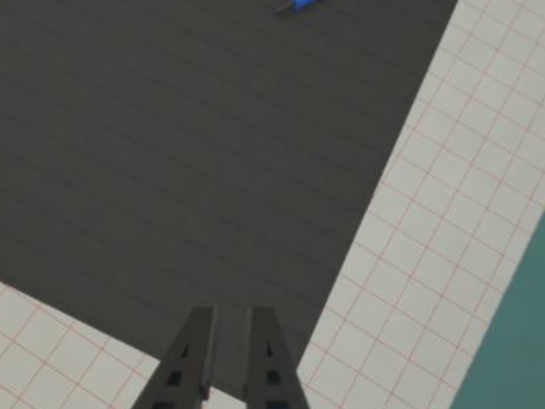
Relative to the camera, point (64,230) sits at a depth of 12.6 in.
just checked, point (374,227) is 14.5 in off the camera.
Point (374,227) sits 14.5 in from the camera.
